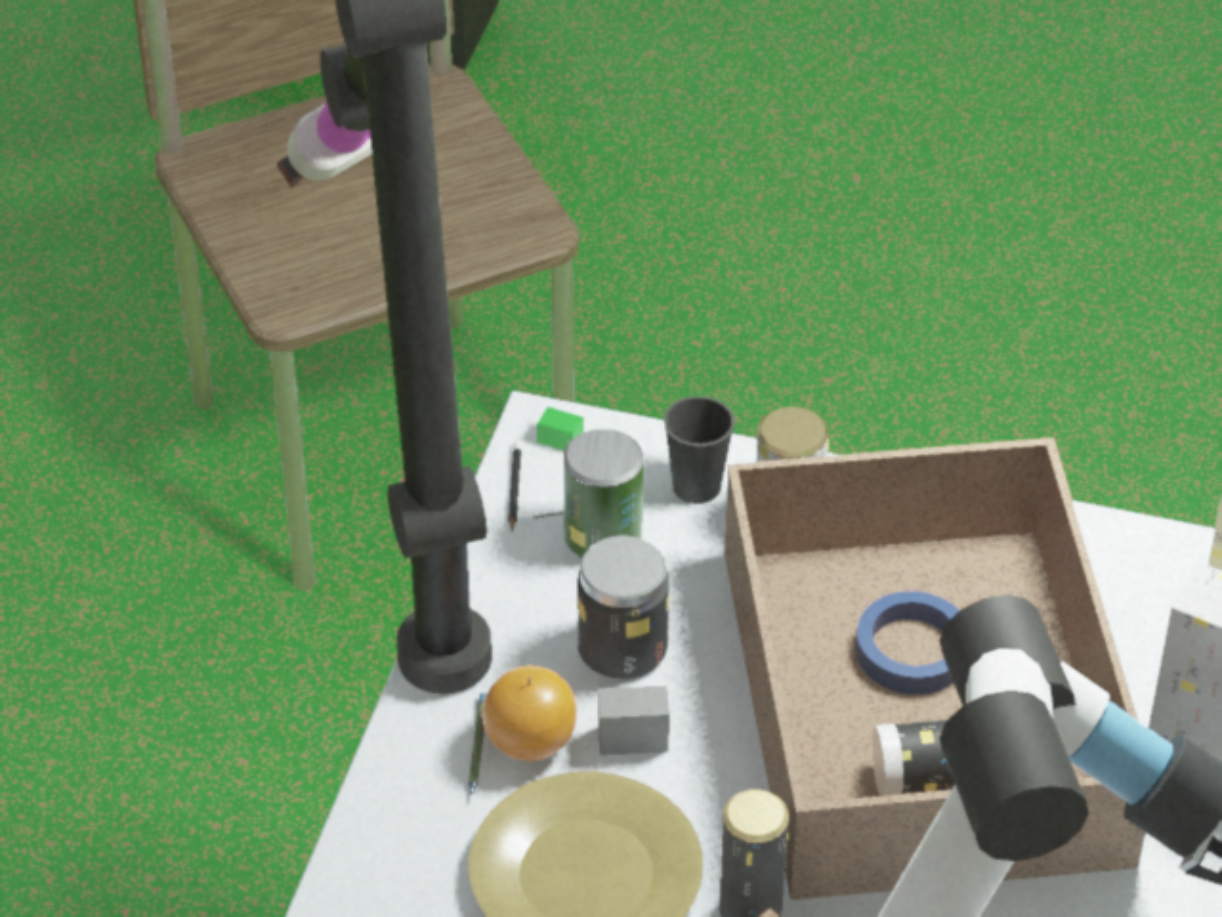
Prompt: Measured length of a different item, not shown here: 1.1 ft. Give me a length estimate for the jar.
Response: 0.4 ft

